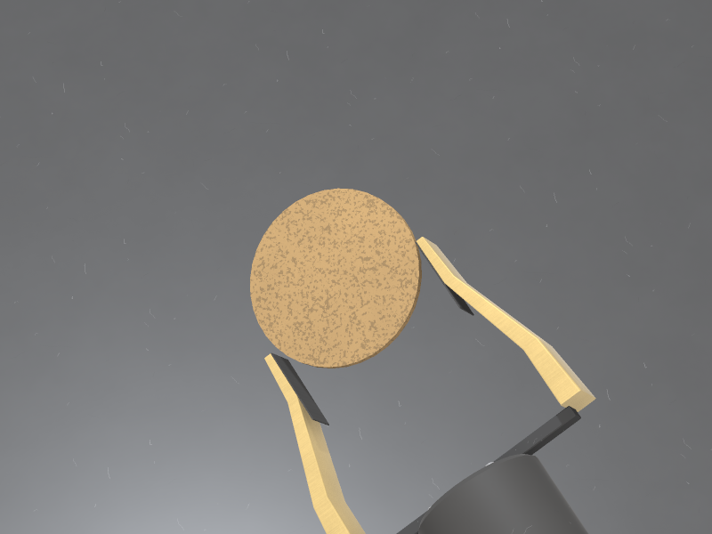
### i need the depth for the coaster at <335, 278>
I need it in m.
Roughly 1.142 m from the viewpoint.

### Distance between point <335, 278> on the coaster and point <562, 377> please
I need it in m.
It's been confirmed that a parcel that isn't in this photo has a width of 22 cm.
About 0.133 m.

